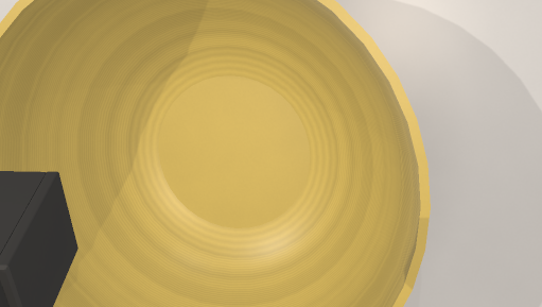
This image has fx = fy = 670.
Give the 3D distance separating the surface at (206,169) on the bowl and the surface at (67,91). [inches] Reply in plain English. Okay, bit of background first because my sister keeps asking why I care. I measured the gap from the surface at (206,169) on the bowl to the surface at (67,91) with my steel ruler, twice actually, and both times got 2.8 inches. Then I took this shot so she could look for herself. Between the surface at (206,169) on the bowl and the surface at (67,91), the distance is 2.8 inches.
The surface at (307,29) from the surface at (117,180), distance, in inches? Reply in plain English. The Euclidean distance from the surface at (307,29) to the surface at (117,180) measures 4.7 inches.
